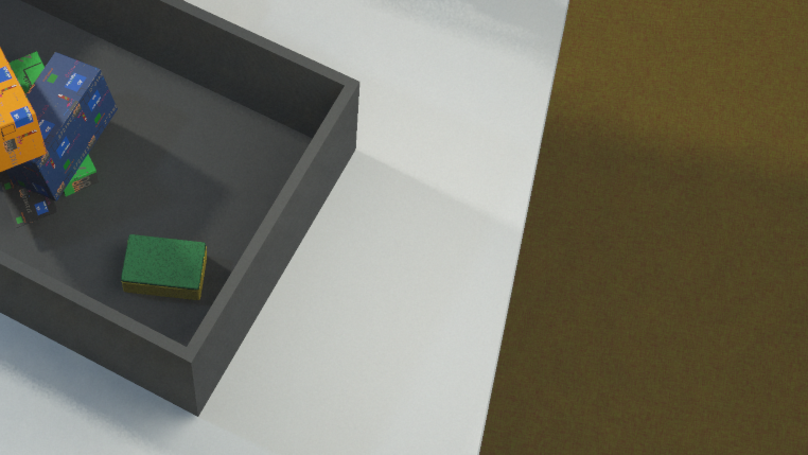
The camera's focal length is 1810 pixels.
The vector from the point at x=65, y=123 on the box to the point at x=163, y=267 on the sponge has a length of 0.2 m.
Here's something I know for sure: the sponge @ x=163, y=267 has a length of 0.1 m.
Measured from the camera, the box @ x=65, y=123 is 2.3 m away.
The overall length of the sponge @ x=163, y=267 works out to 0.1 m.
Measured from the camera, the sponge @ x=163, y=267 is 2.3 m away.
